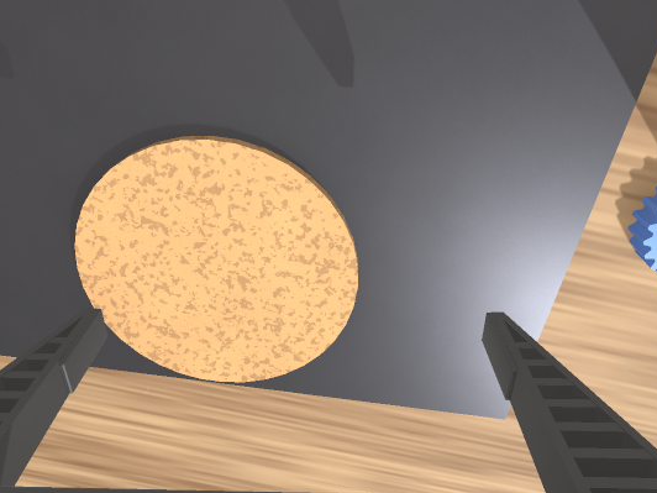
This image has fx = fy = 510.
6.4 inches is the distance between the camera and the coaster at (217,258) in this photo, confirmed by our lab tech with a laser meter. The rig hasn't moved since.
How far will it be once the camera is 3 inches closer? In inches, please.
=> 3.4 inches
